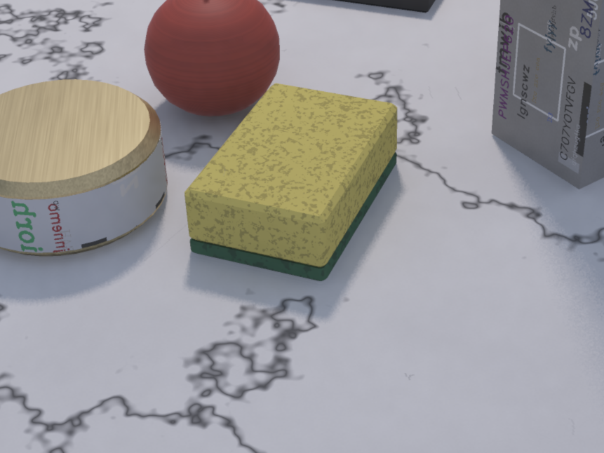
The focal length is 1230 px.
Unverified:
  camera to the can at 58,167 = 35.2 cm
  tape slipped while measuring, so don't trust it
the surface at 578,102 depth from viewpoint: 48.5 cm.
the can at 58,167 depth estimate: 46.9 cm.
